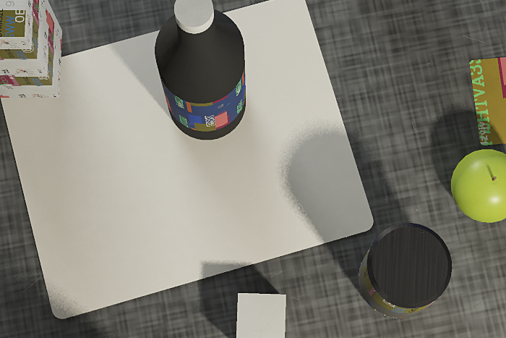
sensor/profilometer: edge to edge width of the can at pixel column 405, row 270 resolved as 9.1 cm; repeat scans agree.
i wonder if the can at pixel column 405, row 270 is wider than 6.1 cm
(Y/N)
Y.
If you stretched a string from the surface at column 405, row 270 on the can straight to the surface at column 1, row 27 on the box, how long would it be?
50.7 cm.
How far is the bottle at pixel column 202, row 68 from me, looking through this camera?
140.9 cm.
